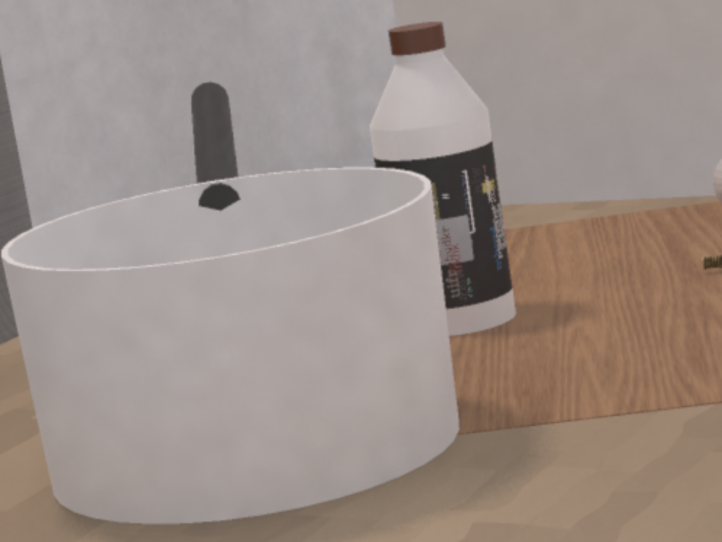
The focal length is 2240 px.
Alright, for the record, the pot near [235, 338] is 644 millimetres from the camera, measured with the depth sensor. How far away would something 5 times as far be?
3220 millimetres
